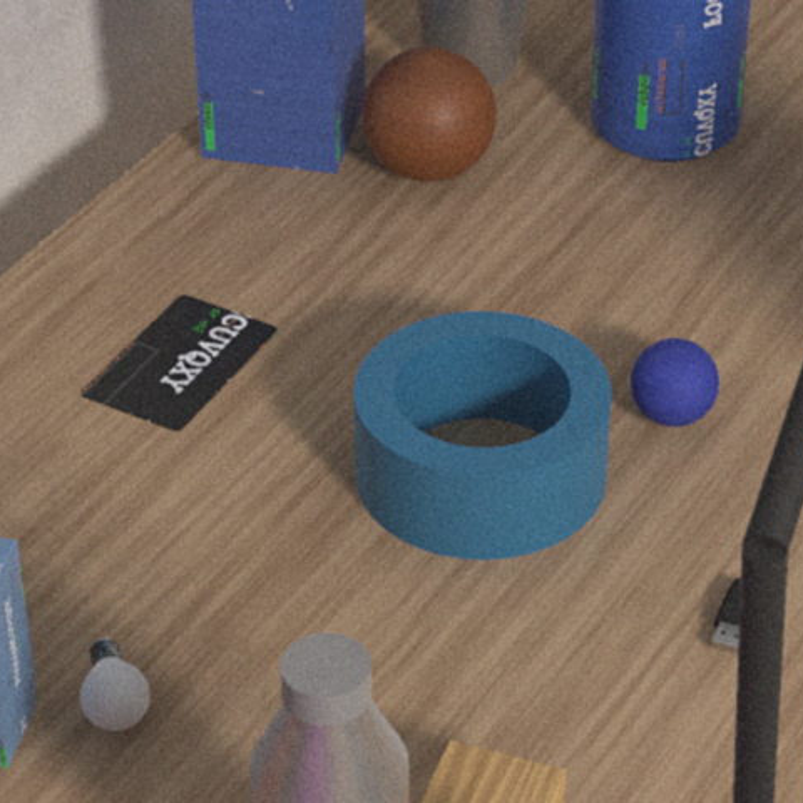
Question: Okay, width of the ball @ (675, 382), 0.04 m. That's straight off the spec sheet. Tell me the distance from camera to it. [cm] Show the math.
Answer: Actual size ≈ 4.0 cm, as given
Edges: (631, 382), (718, 382)
Size in pixels = 718 - 631 = 87 px
Focal length ≈ 2800 px
Depth = focal length × actual size / size in pixels = 2800 × 4.0 / 87 = 128.7 cm
